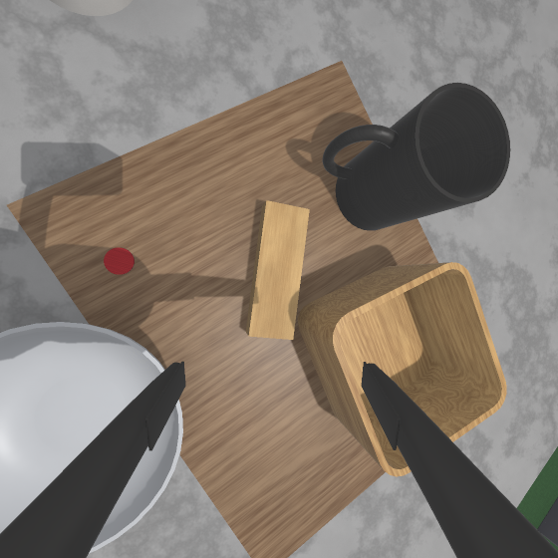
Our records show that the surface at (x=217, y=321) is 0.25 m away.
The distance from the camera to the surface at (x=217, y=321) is 0.25 m.
